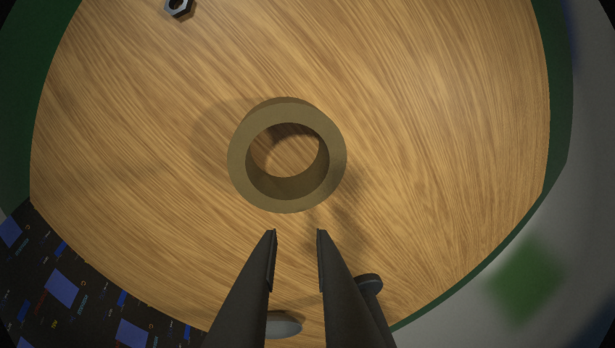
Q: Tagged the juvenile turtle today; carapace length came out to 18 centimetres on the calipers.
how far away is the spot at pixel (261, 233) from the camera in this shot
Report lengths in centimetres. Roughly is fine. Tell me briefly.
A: Roughly 28 centimetres.
